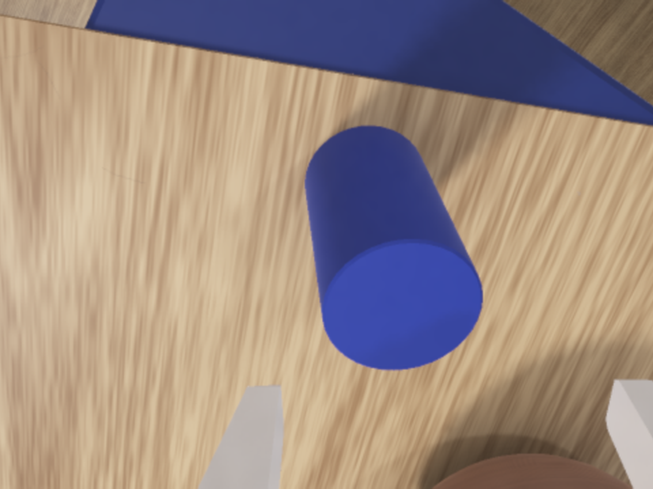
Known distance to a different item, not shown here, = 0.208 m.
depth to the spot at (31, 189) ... 0.219 m
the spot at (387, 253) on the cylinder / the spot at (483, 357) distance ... 0.13 m
